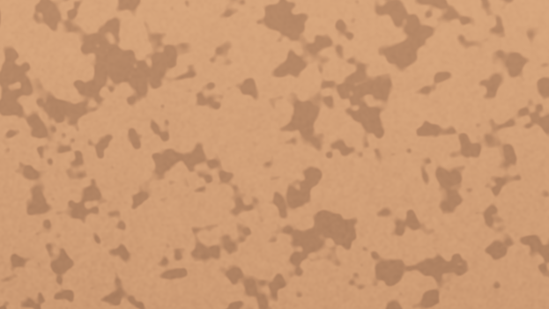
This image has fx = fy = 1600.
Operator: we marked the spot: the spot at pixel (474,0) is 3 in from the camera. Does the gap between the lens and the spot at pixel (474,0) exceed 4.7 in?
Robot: No
